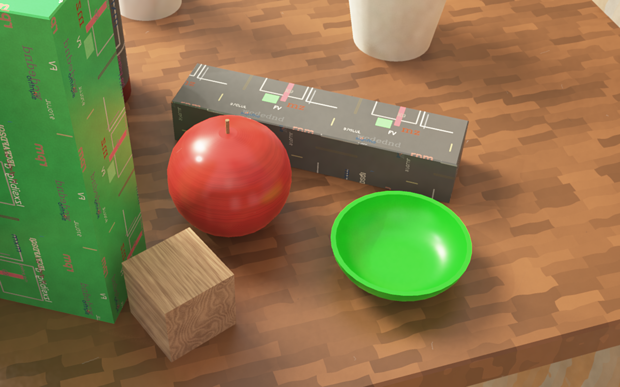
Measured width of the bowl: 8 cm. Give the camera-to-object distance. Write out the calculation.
True size = 8.0 cm (from the question)
Edge pixels: (332, 246), (471, 246)
Apparent size = 471 - 332 = 139 px
Focal length: about 850 px
Distance = focal length * true size / apparent size = 850 * 8.0 / 139 = 48.9 cm
